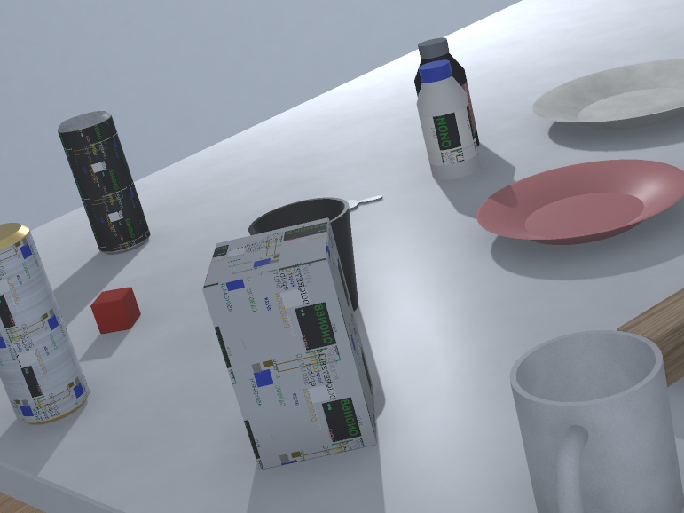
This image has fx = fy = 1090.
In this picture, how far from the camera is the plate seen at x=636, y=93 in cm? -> 115.9
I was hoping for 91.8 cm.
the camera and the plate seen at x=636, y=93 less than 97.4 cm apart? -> nope
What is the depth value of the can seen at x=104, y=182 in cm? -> 105.9
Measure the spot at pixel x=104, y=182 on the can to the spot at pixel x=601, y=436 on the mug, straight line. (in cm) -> 69.6
